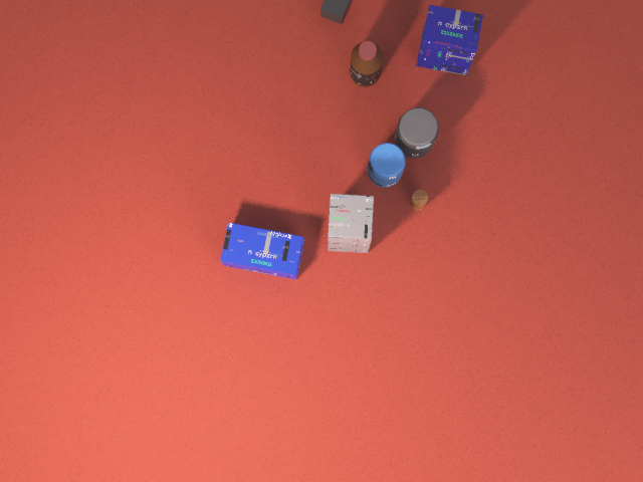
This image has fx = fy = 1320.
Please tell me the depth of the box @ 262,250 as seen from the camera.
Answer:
2.26 meters.
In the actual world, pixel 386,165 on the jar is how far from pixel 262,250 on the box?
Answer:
0.26 meters.
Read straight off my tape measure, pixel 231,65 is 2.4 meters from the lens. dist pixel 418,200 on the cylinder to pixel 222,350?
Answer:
0.44 meters.
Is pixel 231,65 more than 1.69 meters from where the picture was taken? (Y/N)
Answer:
Y.
